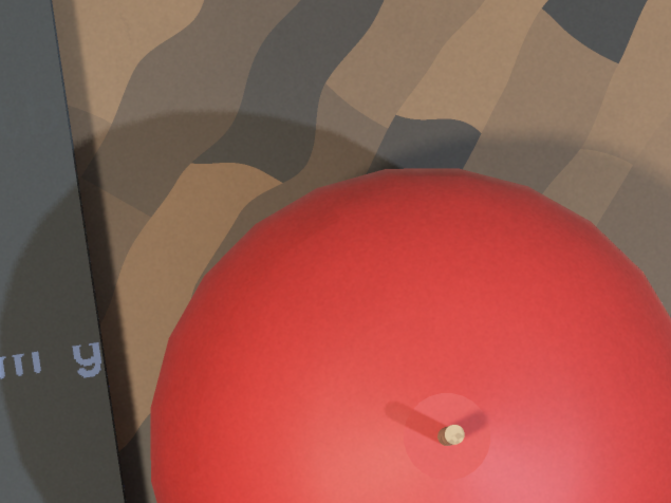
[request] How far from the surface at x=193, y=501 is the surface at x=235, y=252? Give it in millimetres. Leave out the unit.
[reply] 37
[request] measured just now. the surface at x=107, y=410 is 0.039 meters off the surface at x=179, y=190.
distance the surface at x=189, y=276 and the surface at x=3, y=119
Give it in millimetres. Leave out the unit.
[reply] 39
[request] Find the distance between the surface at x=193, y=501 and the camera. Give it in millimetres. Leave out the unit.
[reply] 355
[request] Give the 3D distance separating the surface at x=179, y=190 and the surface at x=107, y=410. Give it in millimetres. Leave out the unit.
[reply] 39
